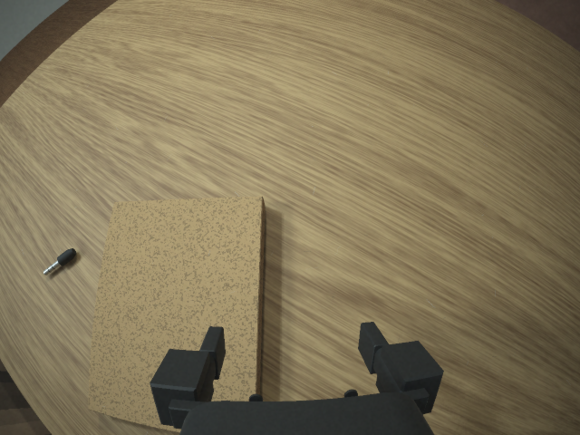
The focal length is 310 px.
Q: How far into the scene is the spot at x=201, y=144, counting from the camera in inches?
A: 13 inches
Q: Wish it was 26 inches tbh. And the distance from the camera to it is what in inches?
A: 13 inches
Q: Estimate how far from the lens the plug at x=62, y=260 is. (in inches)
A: 11 inches
